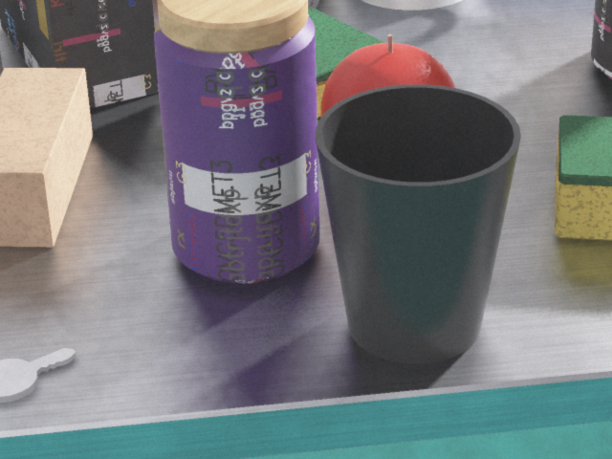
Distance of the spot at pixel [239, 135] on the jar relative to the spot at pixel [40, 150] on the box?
13.1 cm.

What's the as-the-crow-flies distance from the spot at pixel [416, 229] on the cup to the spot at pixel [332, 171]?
4.4 cm.

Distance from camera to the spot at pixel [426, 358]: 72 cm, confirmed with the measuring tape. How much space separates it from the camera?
72 cm.

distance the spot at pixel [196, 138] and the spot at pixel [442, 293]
13.7 cm.

